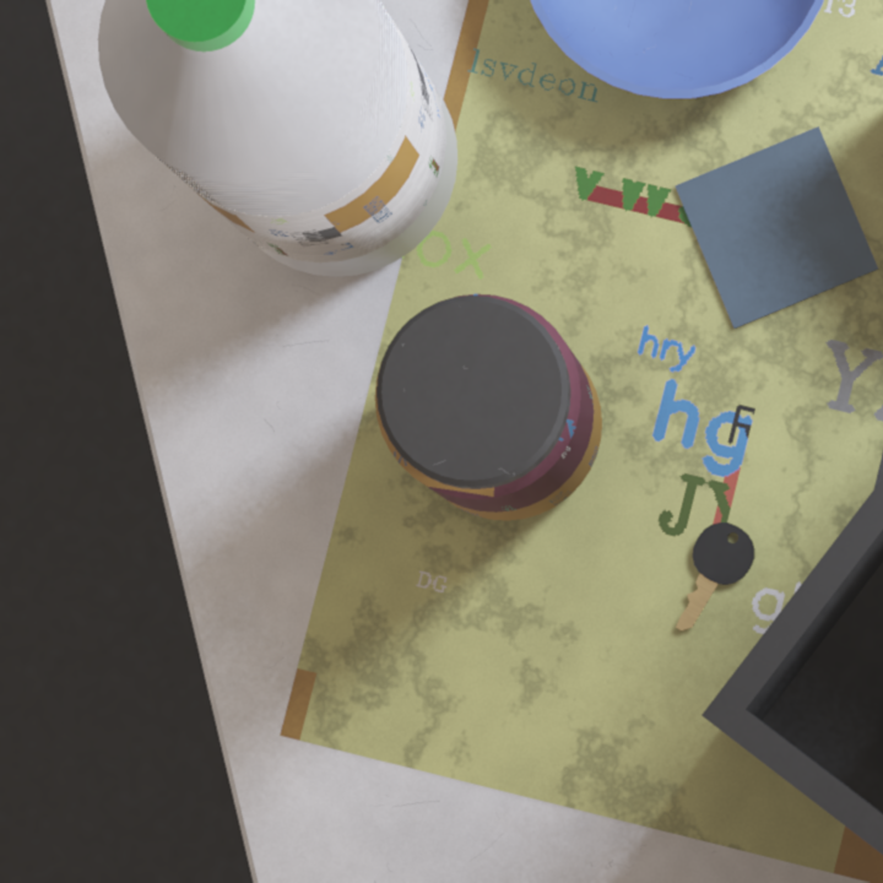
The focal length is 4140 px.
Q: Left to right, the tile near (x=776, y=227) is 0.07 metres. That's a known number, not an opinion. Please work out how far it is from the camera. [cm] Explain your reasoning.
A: True size = 7.0 cm (from the question)
Endpoints: (704, 257), (848, 197)
Size in pixels = √((848 - 704)² + (257 - 197)²) = 156 px
Depth = focal length × true size / size in pixels = 4140 × 7.0 / 156 = 185.8 cm
